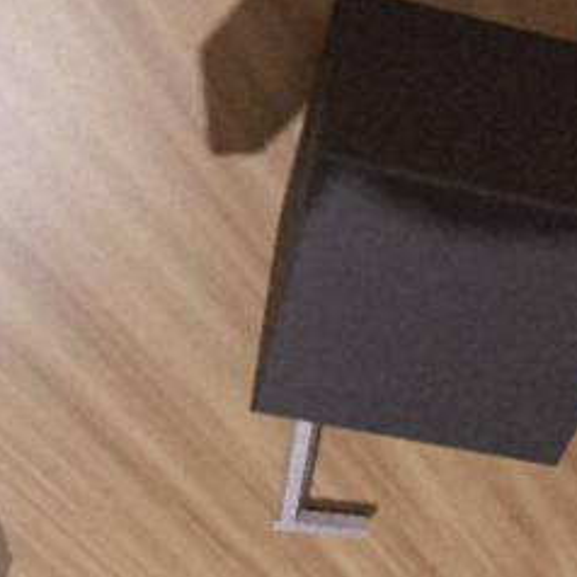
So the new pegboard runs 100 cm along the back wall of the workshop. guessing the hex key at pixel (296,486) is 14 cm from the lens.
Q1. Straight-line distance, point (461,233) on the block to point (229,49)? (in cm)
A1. 4.2 cm.

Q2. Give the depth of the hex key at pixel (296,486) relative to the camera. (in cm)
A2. 16.7 cm.

